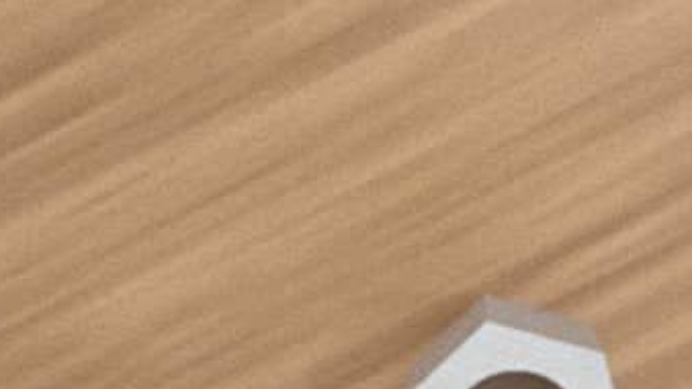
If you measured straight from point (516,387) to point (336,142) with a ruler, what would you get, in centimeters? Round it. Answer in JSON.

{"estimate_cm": 6}

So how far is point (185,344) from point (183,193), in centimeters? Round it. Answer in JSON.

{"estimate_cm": 3}

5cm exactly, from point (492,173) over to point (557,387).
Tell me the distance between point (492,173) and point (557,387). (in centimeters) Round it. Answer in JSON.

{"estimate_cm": 5}

